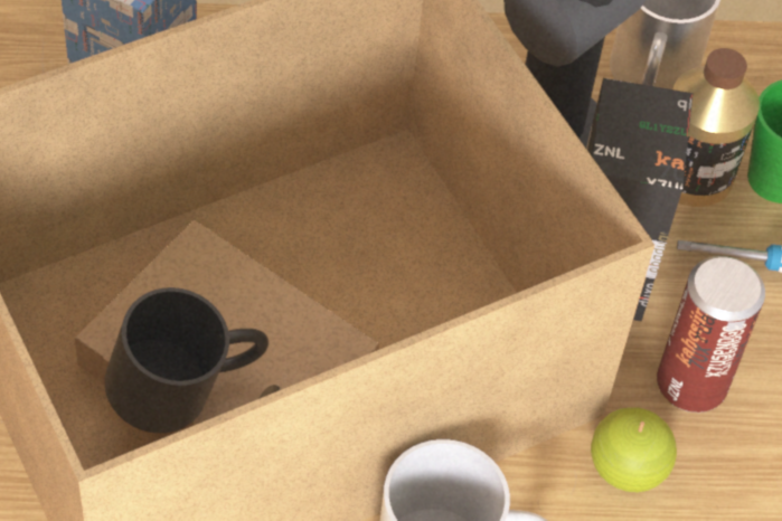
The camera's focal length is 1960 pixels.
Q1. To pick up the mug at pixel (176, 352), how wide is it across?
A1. 10 centimeters

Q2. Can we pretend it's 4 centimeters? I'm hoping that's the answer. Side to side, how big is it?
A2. 10 centimeters

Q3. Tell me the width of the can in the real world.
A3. 5 centimeters

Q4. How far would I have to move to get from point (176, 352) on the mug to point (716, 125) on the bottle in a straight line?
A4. 44 centimeters

